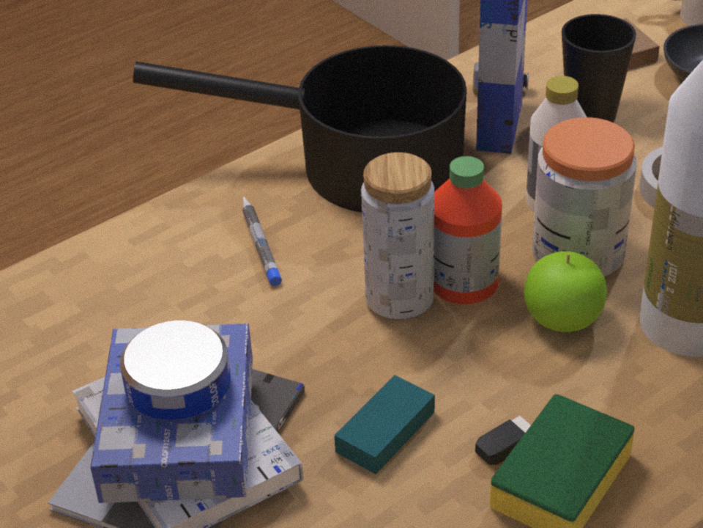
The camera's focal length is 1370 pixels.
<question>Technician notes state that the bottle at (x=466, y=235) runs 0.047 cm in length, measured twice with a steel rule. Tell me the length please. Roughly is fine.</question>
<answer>0.047 cm can't be right. It looks like about 14 cm.</answer>
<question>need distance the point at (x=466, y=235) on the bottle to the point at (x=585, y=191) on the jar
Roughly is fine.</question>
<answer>11 cm</answer>
